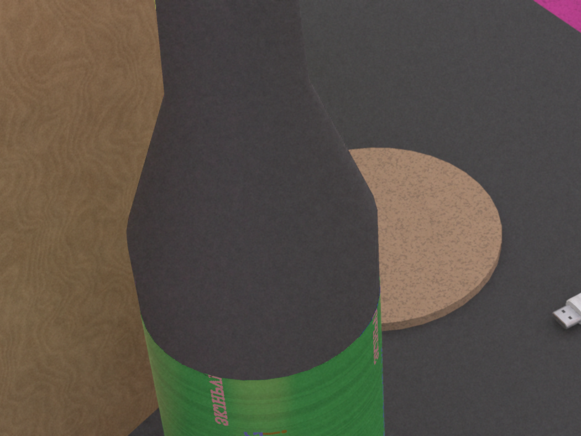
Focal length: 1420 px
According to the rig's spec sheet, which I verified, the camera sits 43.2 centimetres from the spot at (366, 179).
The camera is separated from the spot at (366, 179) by 43.2 centimetres.
